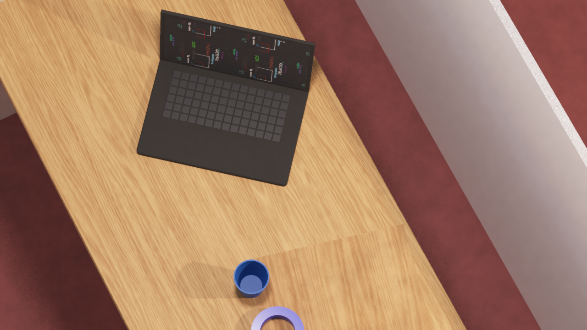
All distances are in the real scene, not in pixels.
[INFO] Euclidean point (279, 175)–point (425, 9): 58 centimeters.
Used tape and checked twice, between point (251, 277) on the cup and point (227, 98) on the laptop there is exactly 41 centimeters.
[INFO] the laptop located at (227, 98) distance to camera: 520 centimeters.
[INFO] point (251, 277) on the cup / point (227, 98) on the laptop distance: 41 centimeters.
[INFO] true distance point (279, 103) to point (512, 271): 91 centimeters.
